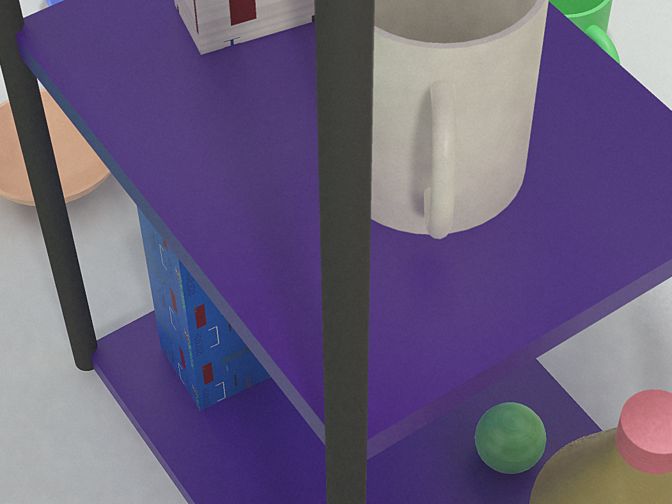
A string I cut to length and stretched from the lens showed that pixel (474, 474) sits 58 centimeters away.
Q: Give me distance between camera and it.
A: 58 centimeters
